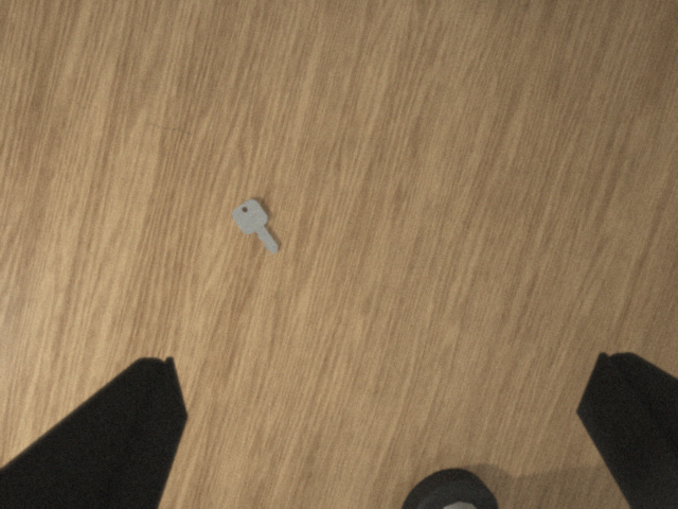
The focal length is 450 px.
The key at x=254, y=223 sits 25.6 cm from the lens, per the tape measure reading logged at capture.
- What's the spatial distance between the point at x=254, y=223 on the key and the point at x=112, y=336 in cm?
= 10
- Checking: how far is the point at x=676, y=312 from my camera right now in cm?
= 35
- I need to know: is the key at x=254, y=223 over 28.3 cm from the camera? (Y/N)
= N
